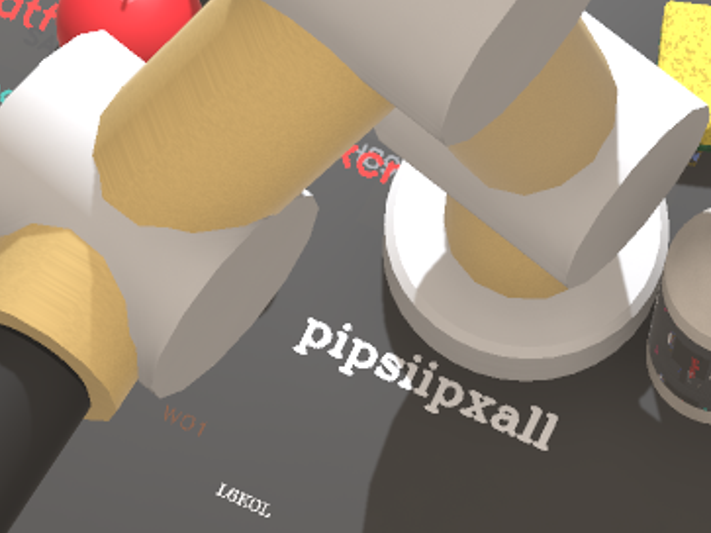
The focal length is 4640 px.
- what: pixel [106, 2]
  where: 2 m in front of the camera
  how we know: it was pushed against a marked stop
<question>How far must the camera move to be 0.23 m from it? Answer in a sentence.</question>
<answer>Going by the figure you gave, it's 1.77 m.</answer>
